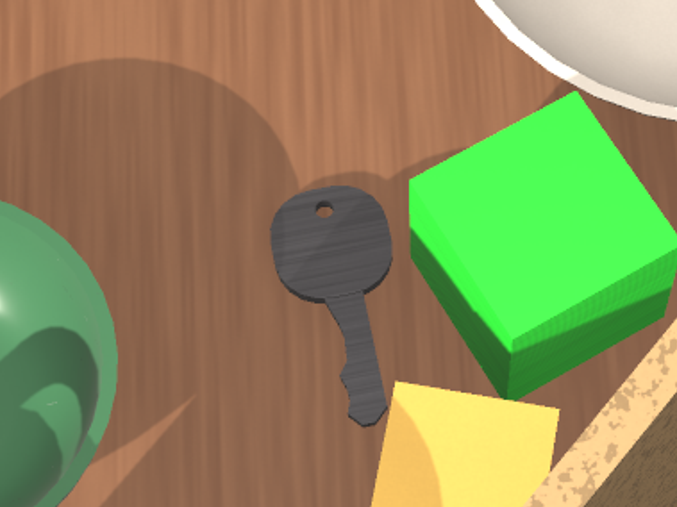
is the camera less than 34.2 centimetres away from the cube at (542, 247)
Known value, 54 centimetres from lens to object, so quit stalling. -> Nope.
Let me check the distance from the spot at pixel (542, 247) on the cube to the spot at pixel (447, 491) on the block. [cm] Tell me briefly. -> Straight line: 6.6 centimetres.
